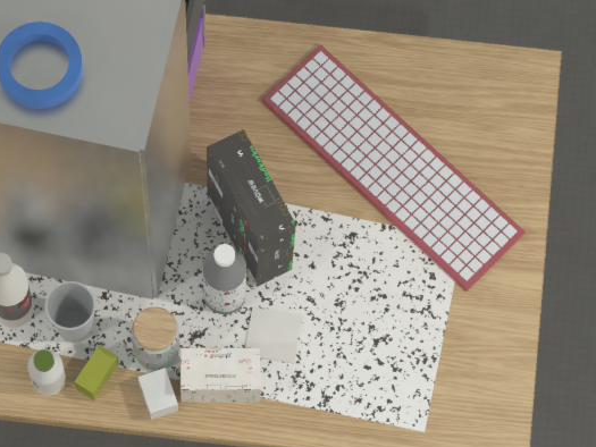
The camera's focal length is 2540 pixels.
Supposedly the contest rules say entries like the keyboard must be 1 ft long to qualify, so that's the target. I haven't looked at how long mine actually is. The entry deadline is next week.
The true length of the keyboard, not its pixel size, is 1.4 ft.
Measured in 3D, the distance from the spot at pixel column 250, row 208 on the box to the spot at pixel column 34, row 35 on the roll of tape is 1.7 ft.
